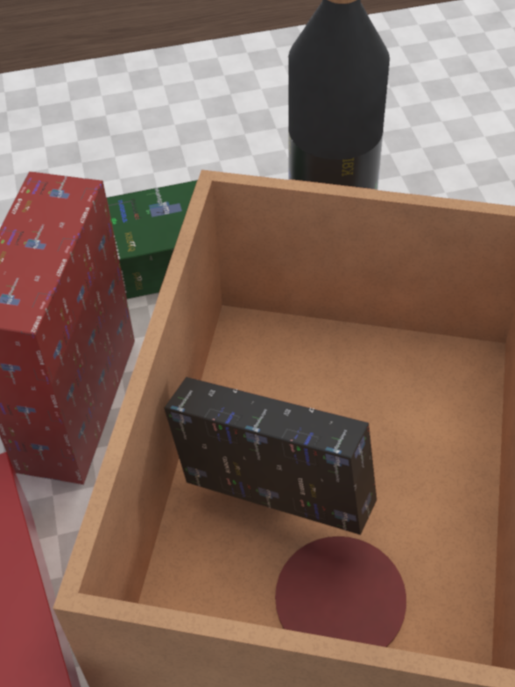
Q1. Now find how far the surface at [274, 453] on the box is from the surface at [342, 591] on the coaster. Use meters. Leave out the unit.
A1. 0.14

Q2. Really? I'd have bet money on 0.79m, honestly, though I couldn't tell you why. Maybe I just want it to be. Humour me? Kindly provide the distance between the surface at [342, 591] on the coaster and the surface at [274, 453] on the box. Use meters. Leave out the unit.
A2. 0.14

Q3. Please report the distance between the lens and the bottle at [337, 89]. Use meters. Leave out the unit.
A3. 0.81

